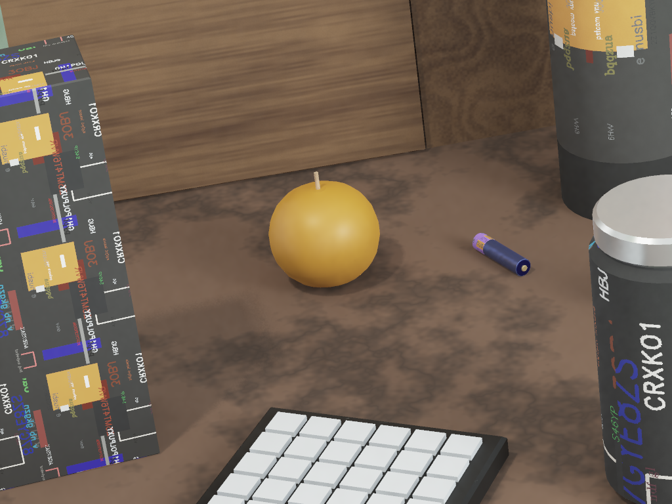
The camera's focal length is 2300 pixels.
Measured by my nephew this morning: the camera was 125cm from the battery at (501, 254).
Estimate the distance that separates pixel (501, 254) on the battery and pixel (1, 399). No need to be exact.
I get 30cm.
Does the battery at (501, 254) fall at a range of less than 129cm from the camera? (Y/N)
Y
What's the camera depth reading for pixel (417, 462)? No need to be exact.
Depth: 107cm.
